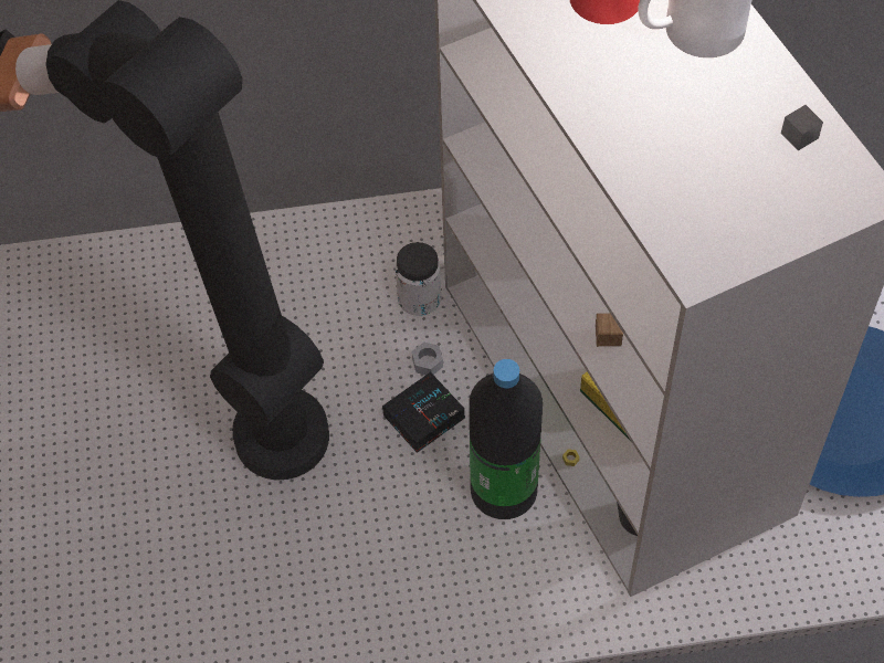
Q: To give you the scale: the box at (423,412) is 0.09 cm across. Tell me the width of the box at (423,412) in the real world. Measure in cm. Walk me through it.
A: 0.09 cm can't be right, so I'll go by the picture.
Depth ≈ 222.7 cm
Edge pixels: (398, 430), (450, 392)
Size in pixels = √((450 - 398)² + (430 - 392)²) = 64 px
Focal length ≈ 1680 px
Physical size = depth × size in pixels / focal length = 222.7 × 64 / 1680 = 8.5 cm
